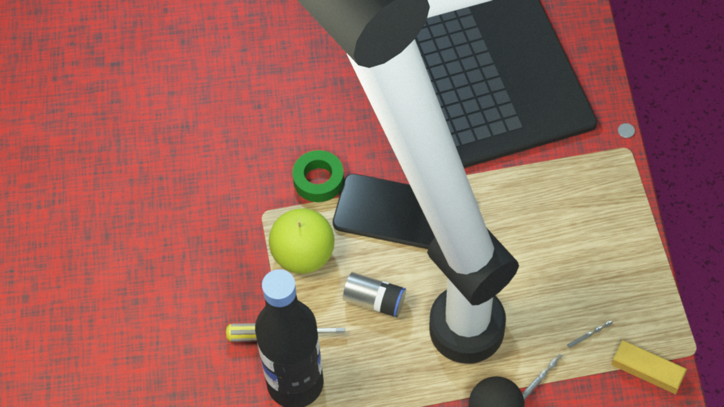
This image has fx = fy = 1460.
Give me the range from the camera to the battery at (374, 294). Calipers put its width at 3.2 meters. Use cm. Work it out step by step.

3.2 meters can't be right, so I'll go by the picture.
Actual size ≈ 3.2 cm
Edges: (369, 308), (378, 280)
Size in the image = √((378 − 369)² + (308 − 280)²) = 29 px
Distance from the camera = focal length × actual size ÷ size in the image = 1460 × 3.2 ÷ 29 = 161.1 cm
